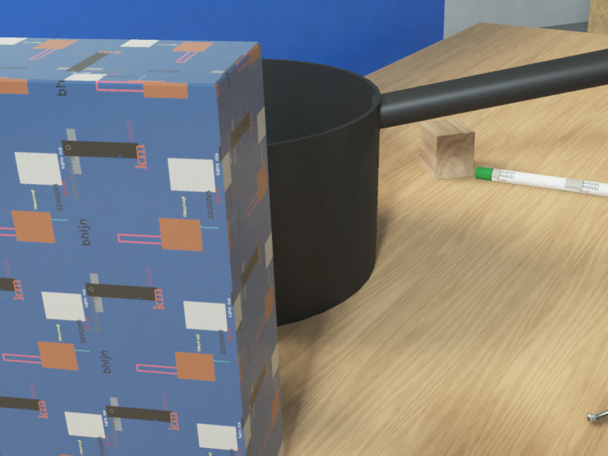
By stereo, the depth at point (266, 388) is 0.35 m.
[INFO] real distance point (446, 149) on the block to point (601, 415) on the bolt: 0.33 m.
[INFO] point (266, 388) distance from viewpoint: 0.35 m.
